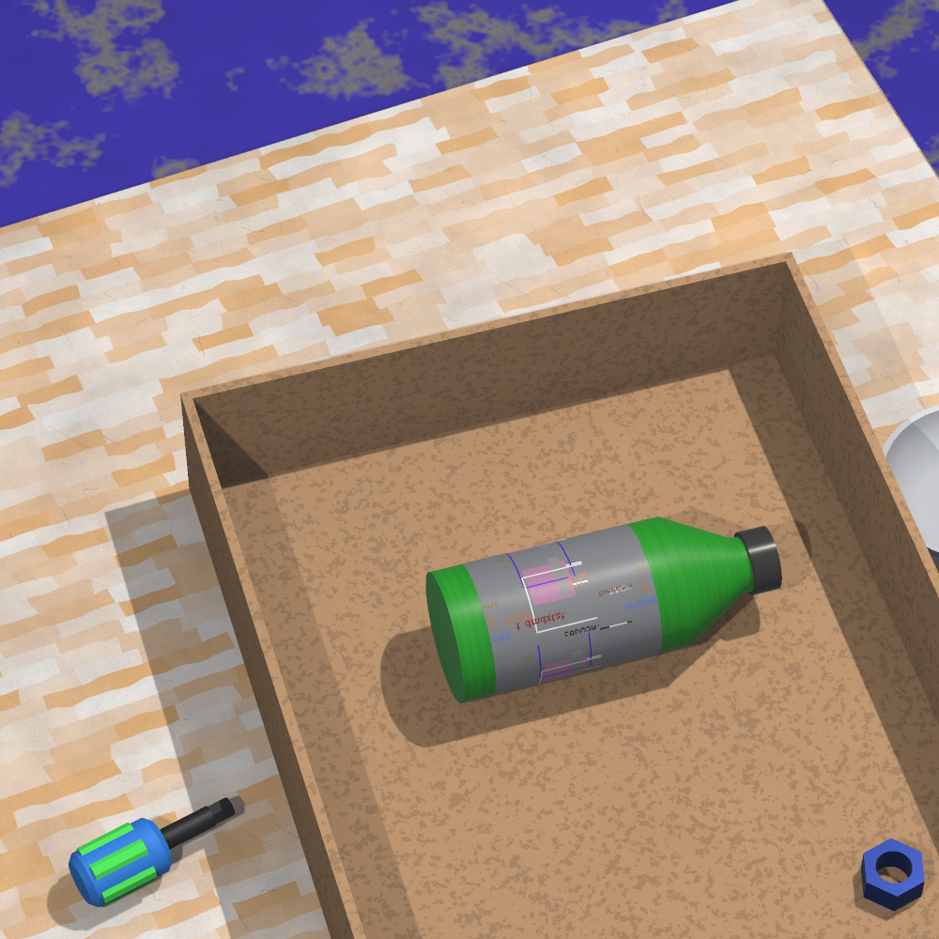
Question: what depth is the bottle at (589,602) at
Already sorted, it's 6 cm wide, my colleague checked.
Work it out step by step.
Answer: Real size ≈ 6.0 cm (from the question)
Endpoints: (590, 532), (622, 662)
Apparent size = sqrt((622 - 590)^2 + (662 - 532)^2) = 134 px
Focal length ≈ 3650 px
Distance from the camera = focal length * real size / apparent size = 3650 * 6.0 / 134 = 163.4 cm
